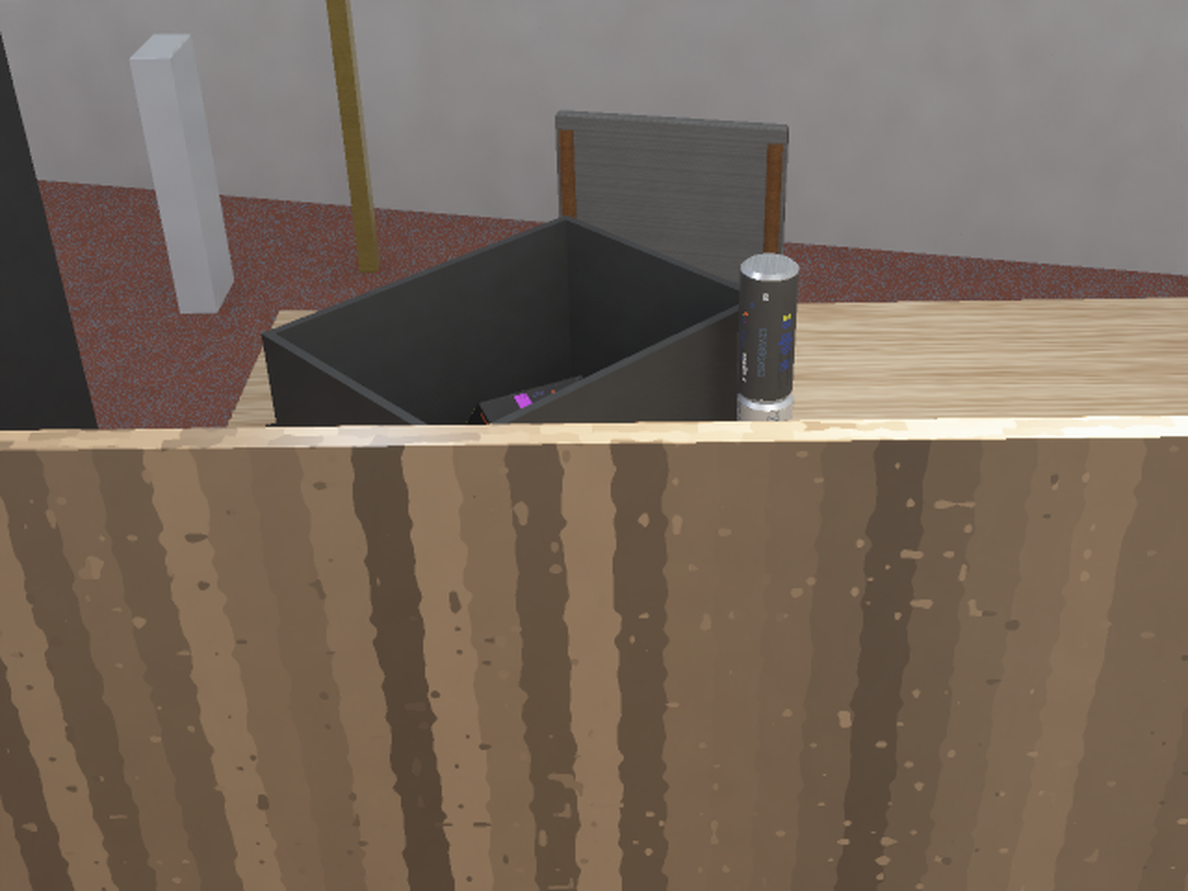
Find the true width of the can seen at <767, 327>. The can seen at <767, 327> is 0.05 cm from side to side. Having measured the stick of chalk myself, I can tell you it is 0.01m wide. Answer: Roughly 0.05m. The 0.05 cm figure must have the wrong number or unit.
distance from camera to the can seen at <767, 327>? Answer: approximately 1.3m
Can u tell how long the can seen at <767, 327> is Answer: approximately 0.14m
